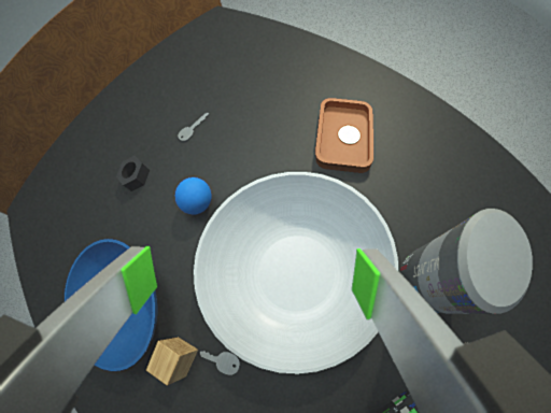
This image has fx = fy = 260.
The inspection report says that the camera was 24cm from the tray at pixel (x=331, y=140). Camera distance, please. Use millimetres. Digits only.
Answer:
240
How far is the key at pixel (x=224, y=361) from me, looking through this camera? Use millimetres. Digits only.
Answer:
182
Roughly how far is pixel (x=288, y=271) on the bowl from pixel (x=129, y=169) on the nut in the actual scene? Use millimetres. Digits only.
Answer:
207
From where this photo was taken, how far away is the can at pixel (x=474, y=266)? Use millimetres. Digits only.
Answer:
93
